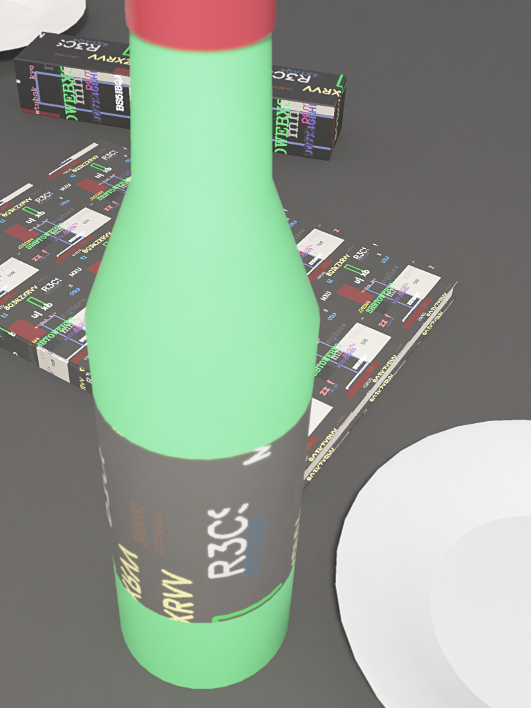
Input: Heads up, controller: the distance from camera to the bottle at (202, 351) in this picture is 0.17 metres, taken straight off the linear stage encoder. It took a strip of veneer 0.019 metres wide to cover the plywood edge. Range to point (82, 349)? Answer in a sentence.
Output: The distance from the camera to point (82, 349) is 0.33 metres.
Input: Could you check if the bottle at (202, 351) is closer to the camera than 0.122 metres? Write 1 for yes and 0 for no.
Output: 0
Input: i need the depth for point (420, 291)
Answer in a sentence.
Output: Along the camera's viewing axis, point (420, 291) is 0.362 metres out.
